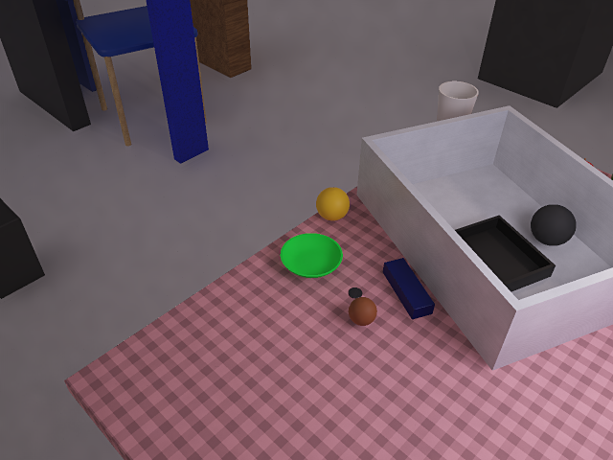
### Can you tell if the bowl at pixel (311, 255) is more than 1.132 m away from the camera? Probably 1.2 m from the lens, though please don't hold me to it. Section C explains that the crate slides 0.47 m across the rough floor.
nope

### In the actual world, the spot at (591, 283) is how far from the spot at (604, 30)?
2.689 m

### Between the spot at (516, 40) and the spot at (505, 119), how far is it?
2.126 m

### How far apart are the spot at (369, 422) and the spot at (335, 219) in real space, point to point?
0.359 m

